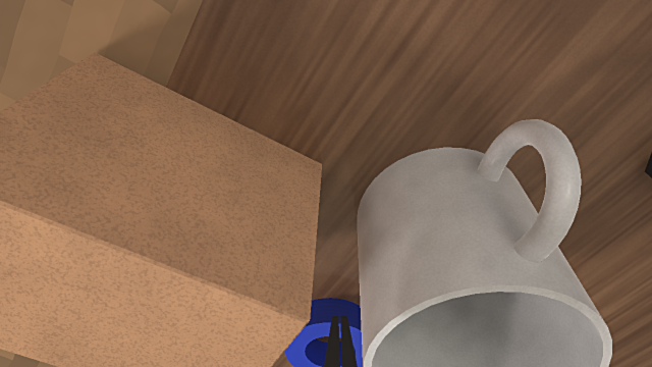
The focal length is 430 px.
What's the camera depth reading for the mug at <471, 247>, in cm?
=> 15.2
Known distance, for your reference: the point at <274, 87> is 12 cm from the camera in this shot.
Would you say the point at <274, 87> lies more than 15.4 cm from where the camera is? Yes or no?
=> No.
